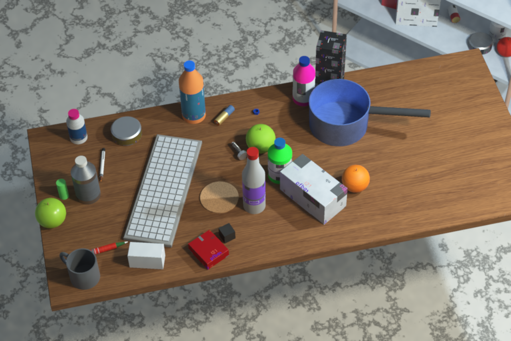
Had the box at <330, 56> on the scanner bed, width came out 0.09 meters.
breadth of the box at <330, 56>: 0.09 meters.
